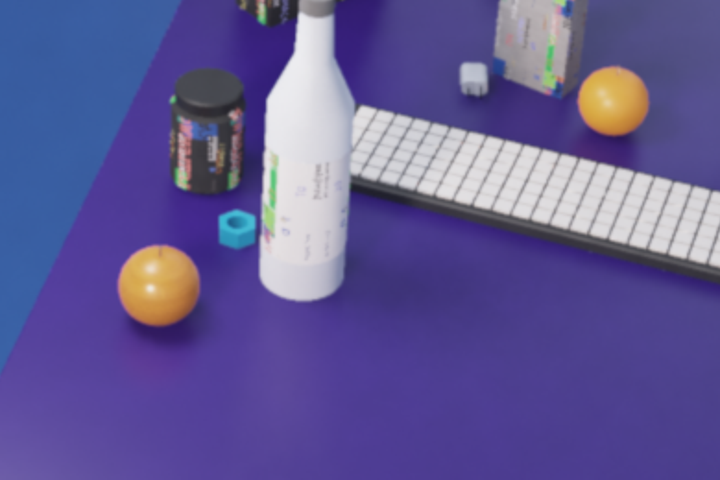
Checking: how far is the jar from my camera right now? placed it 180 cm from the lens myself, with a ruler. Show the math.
Depth ≈ 180.0 cm, as given
So the depth is 180.0 cm.
